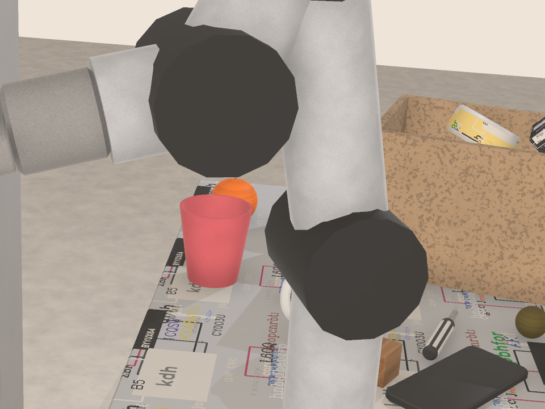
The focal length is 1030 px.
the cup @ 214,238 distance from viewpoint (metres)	1.097
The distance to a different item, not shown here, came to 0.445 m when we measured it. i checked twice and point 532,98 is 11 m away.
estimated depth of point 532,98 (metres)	11
